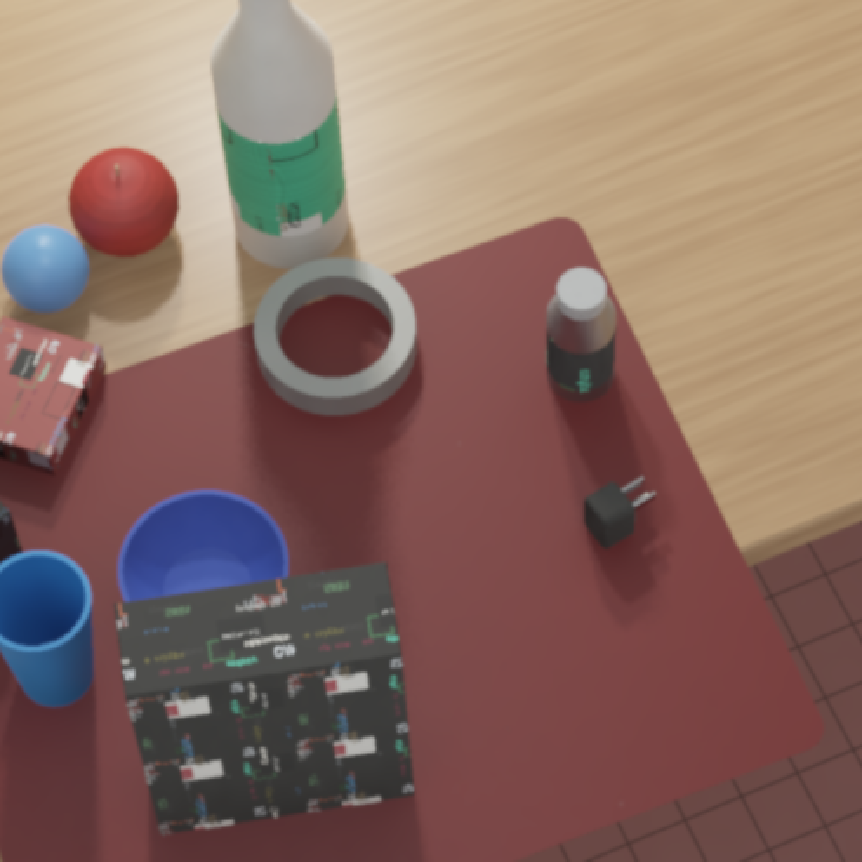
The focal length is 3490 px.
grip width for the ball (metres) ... 0.05
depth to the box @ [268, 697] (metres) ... 1.94
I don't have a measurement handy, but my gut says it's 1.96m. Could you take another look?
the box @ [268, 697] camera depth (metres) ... 1.94
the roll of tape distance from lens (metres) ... 2.26
